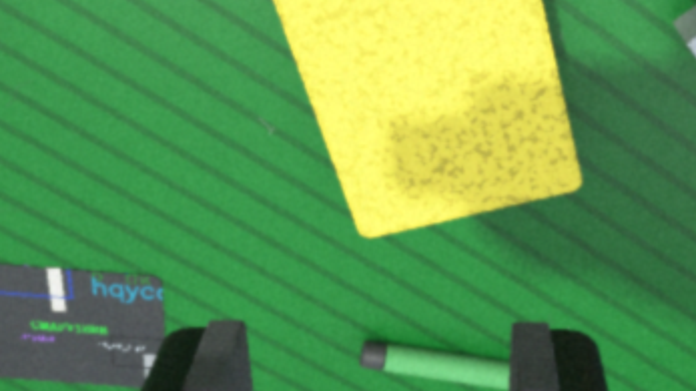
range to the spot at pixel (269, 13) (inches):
12
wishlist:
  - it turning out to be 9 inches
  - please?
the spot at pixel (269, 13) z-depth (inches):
12
